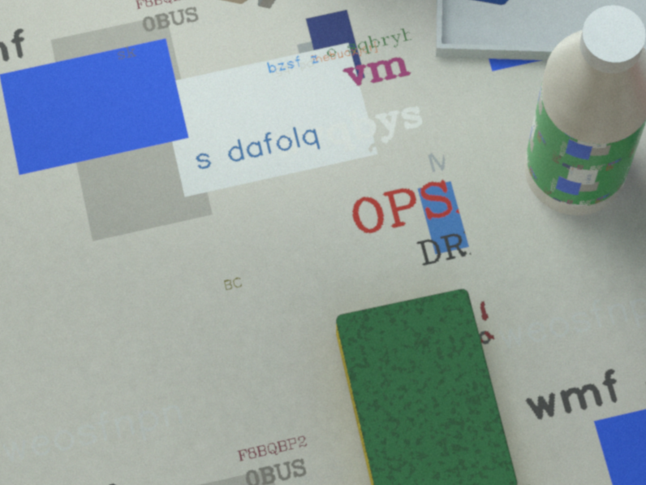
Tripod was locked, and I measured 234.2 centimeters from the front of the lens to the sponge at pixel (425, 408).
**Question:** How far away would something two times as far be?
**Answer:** That would be 468.4 centimeters.

